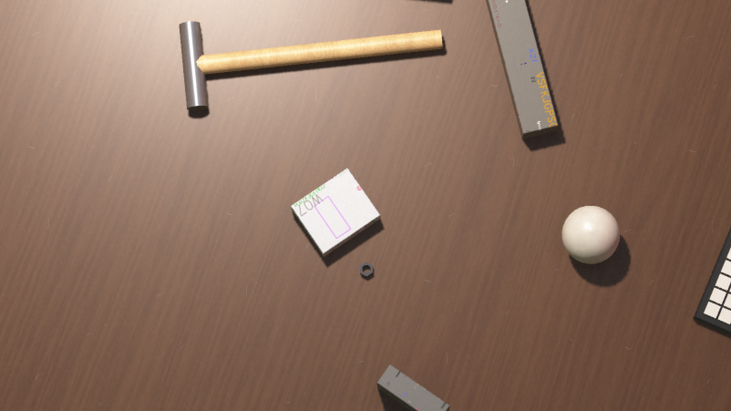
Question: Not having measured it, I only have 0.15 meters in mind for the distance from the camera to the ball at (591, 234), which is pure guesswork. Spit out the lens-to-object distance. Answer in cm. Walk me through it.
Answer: Actual span ~ 7.1 cm
Edge pixels: (561, 234), (619, 234)
Span in the image = 619 - 561 = 58 px
Focal length ~ 2680 px
Distance = focal length * actual span / span in the image = 2680 * 7.1 / 58 = 328.1 cm
